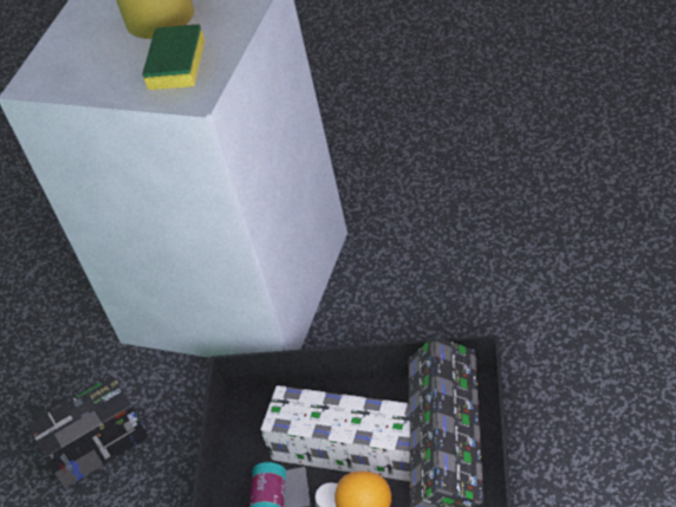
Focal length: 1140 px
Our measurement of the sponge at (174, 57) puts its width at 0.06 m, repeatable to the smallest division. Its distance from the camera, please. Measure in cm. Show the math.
Actual span ≈ 6.0 cm (from the question)
Edge pixels: (147, 59), (201, 54)
Apparent span = sqrt((201 - 147)^2 + (59 - 54)^2) = 54 px
Depth = focal length * actual span / apparent span = 1140 * 6.0 / 54 = 126.7 cm
